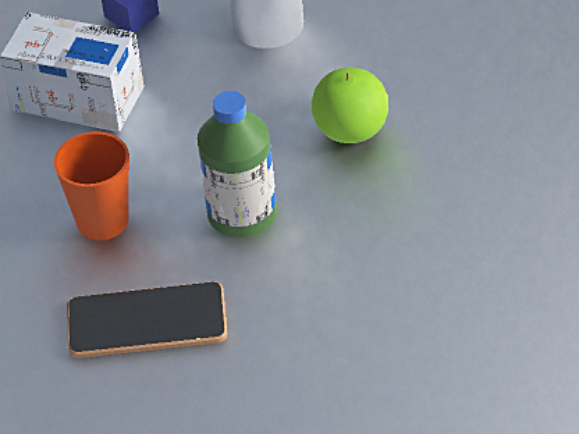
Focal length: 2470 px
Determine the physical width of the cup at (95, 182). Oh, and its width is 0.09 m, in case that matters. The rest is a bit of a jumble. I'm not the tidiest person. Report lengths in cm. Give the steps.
Actual span = 9.0 cm (given)
Answer: 9.0 cm
